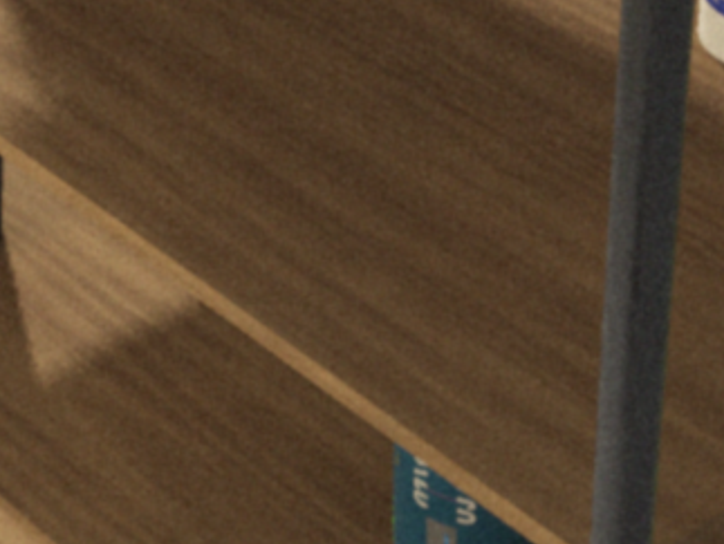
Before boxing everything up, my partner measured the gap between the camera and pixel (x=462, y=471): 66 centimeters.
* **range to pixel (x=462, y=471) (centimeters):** 66
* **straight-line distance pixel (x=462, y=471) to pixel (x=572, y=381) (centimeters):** 5
